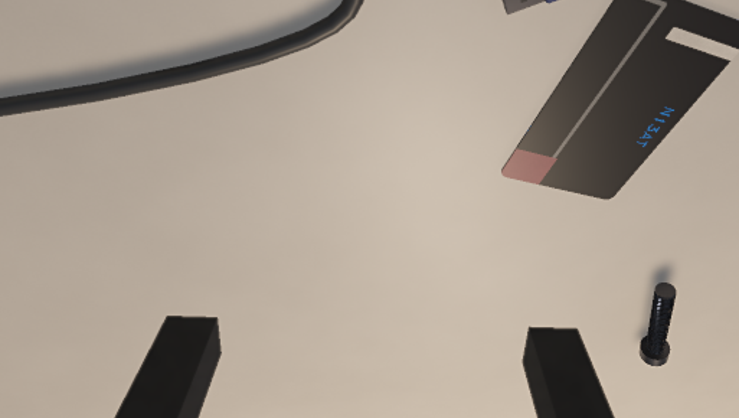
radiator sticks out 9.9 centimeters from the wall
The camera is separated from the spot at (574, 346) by 11.7 centimeters.
